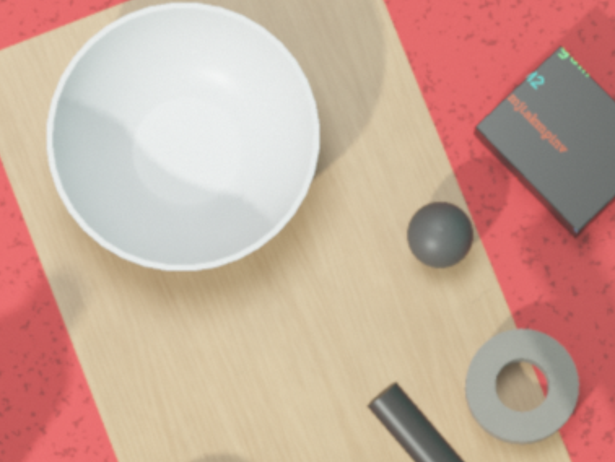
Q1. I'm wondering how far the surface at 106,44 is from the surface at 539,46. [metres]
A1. Approximately 0.26m.

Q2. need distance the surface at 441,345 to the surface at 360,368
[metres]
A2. Approximately 0.05m.

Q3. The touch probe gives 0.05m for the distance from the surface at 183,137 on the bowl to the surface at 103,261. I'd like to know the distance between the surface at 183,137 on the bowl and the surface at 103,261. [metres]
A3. 0.05m.

